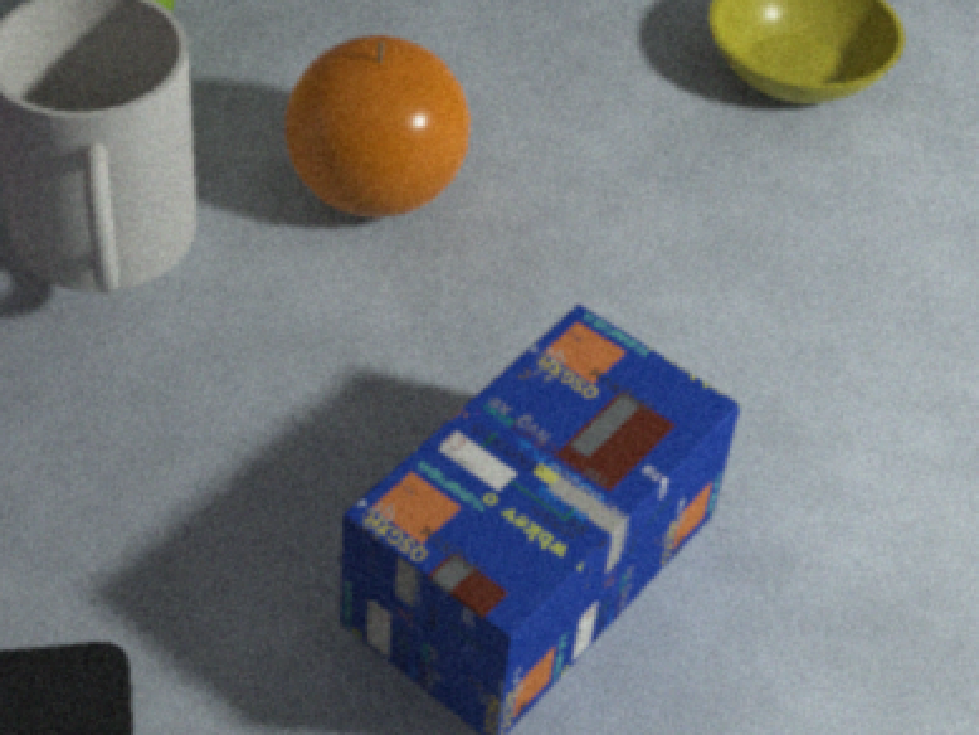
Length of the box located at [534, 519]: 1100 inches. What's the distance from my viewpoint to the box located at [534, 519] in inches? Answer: About 25.4 inches.
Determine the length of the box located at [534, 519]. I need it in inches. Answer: 1100 inches can't be right. It looks like about 5.9 inches.
